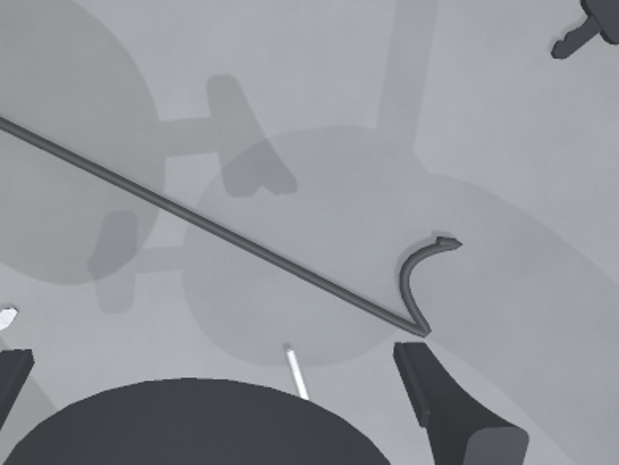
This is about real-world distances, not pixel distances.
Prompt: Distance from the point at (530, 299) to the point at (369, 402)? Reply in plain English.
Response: Measured point to point, the point at (369, 402) and the point at (530, 299) are 7.7cm apart.

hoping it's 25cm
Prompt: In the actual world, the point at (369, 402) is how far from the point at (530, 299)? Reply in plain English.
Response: Straight-line distance, the point at (369, 402) to the point at (530, 299): 7.7cm.

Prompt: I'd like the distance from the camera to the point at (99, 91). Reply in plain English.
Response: The point at (99, 91) sits 18.6cm from the camera.

